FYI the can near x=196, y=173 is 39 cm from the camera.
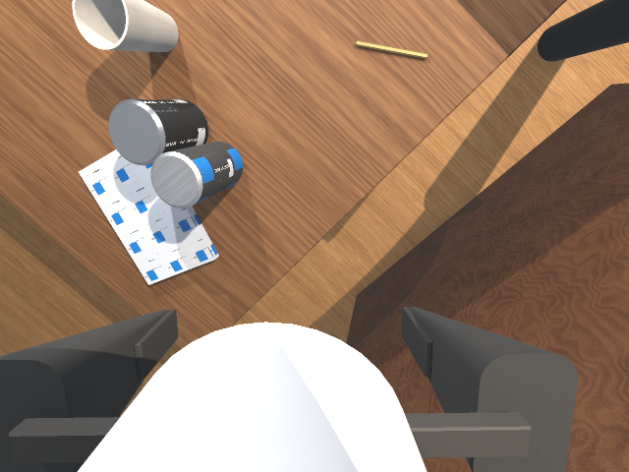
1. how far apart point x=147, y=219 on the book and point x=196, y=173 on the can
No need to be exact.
I get 21 cm.
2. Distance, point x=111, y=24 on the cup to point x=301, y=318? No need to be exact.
It comes to 118 cm.
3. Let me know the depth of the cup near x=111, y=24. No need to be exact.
It's 41 cm away.
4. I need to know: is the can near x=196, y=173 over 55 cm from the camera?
no
